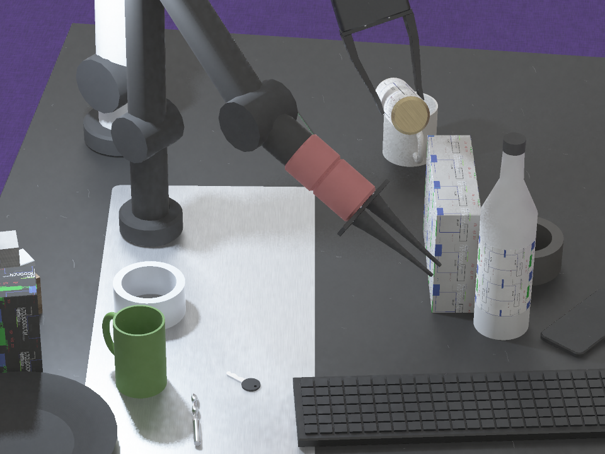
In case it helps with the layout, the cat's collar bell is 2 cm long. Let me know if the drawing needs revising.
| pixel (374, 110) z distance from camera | 351 cm. |
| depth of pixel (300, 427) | 283 cm. |
